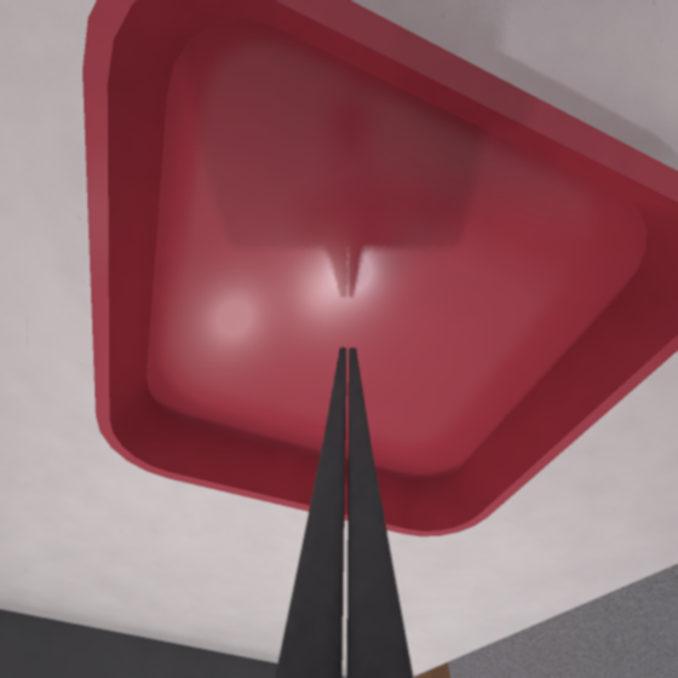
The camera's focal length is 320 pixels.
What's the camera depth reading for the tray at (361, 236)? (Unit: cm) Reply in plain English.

I'd say 15.3 cm.

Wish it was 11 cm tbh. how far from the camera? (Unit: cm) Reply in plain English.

Depth: 15.3 cm.

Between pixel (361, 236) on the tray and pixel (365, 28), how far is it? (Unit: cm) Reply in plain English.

My estimate is 7.4 cm.

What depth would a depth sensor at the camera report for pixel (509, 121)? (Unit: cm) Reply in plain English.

I'd estimate 10.2 cm.

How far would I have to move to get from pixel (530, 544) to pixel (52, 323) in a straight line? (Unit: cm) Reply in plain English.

It comes to 41.1 cm.

